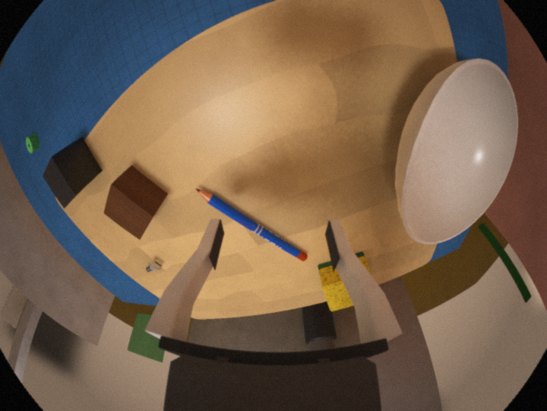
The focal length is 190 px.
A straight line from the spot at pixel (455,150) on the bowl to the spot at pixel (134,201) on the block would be 28.7 centimeters long.
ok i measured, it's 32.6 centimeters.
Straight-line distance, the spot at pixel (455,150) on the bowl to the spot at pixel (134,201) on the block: 32.6 centimeters.
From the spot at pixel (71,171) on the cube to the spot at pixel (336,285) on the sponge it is 31.9 centimeters.
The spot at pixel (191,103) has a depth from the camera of 12.2 centimeters.
